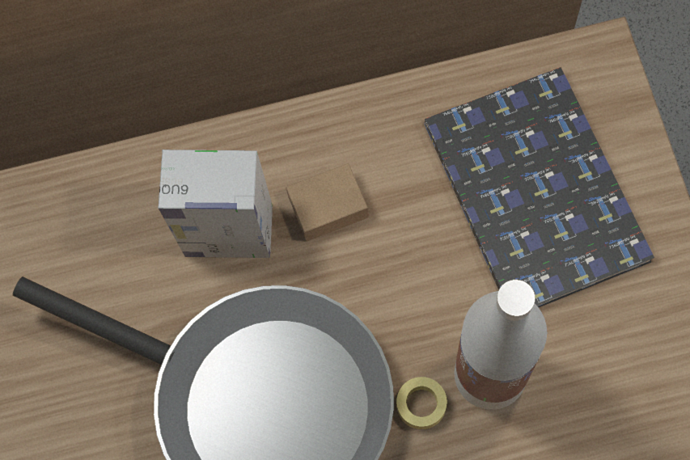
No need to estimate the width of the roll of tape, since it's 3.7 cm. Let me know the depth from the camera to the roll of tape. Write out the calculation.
True span: about 3.7 cm, as given
Edge pixels: (397, 403), (446, 403)
Apparent span = 446 - 397 = 49 px
Focal length: about 1270 px
Depth = focal length * true span / apparent span = 1270 * 3.7 / 49 = 95.9 cm
